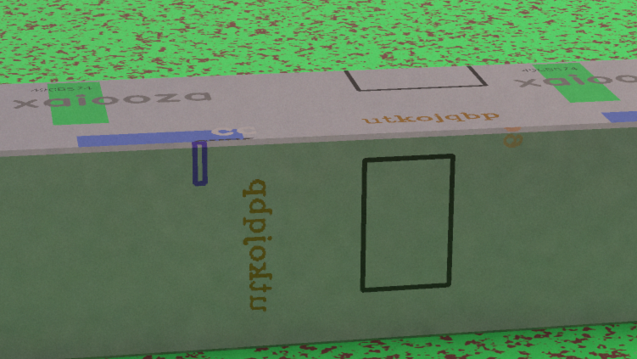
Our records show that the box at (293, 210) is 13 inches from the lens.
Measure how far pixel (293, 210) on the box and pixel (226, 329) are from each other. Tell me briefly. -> 1 inch
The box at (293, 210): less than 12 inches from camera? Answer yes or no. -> No
